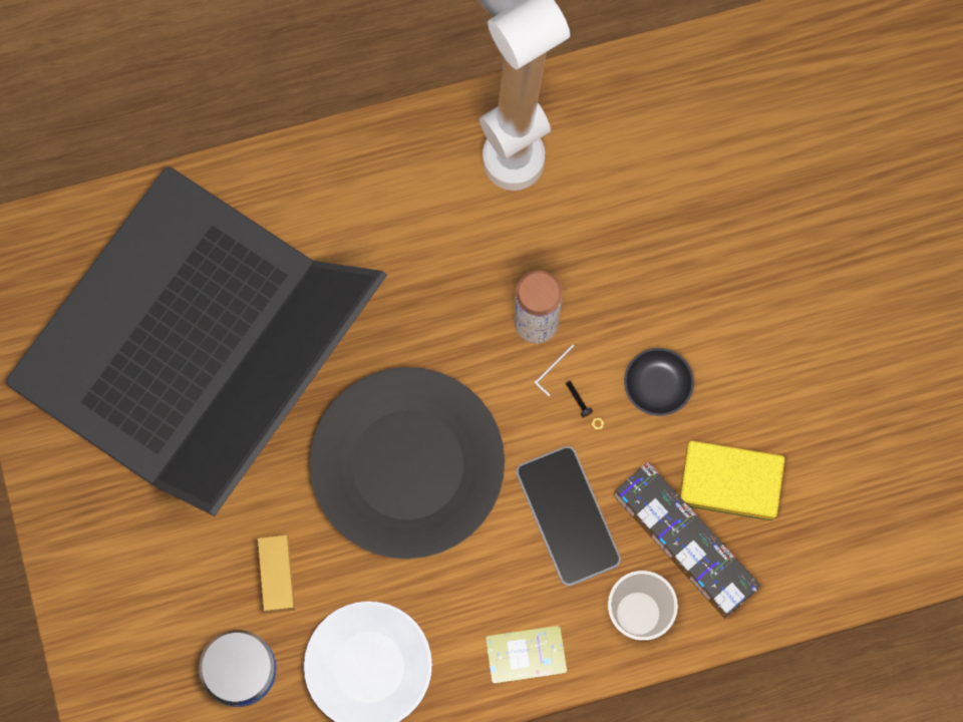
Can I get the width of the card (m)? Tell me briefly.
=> Looks like 0.05 m.
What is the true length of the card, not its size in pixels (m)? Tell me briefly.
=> Looks like 0.09 m.
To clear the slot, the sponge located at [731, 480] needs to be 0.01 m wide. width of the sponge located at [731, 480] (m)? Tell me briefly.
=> Around 0.08 m, I'd say.
